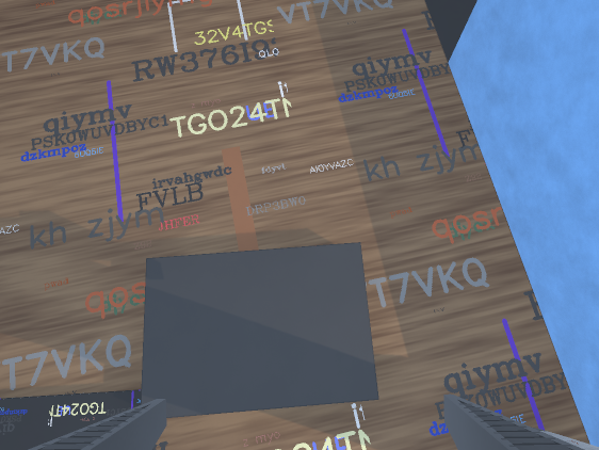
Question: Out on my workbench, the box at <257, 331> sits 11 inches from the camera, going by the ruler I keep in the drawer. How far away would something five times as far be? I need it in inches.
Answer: That would be 55 inches.

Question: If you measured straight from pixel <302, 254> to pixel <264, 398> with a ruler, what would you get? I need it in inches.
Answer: Straight line: 4 inches.

